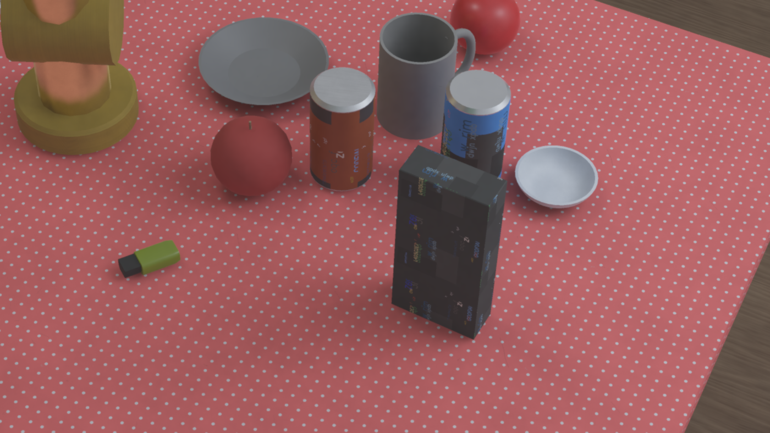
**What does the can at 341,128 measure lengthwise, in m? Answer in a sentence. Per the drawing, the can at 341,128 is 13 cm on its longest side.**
I'll go with the given 0.13m.

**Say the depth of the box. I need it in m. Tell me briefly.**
Depth: 1.48m.

